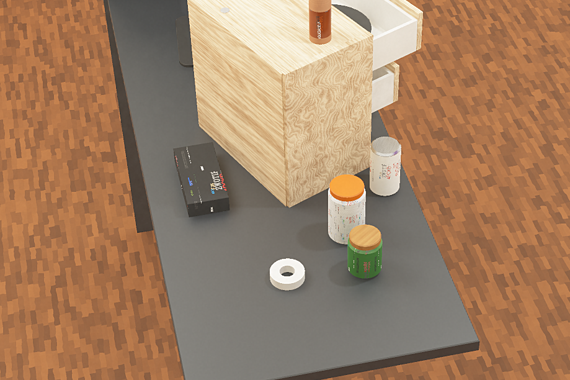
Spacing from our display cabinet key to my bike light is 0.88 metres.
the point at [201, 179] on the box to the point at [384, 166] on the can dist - 0.4 metres
